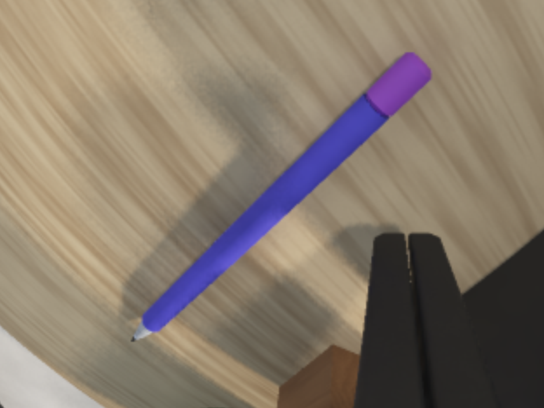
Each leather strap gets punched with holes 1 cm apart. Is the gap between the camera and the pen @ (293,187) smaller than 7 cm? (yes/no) No.
